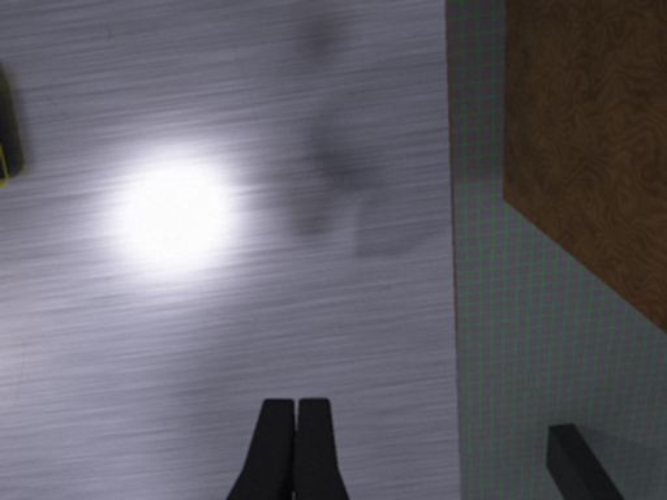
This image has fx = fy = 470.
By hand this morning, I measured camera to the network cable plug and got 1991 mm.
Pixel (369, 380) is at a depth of 246 mm.
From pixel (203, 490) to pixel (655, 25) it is 636 mm.
